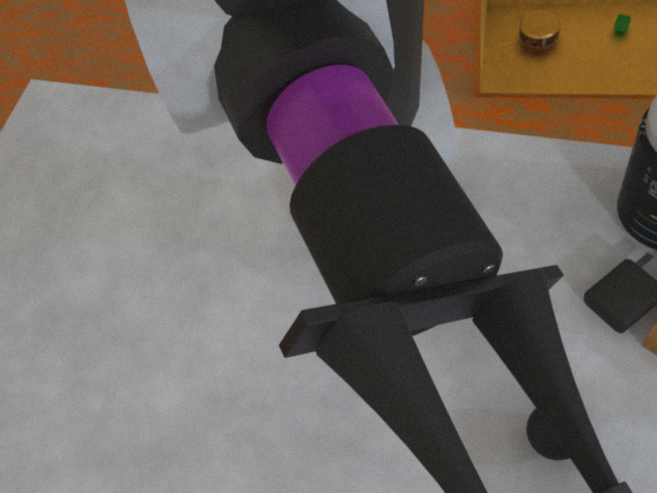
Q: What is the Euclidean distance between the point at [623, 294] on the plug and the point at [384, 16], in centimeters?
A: 36.6 centimeters.
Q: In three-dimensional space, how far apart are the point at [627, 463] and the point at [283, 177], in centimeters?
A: 39.4 centimeters.
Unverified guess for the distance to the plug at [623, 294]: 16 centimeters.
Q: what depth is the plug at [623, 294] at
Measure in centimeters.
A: 60 centimeters.
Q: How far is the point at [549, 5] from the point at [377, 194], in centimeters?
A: 158.2 centimeters.
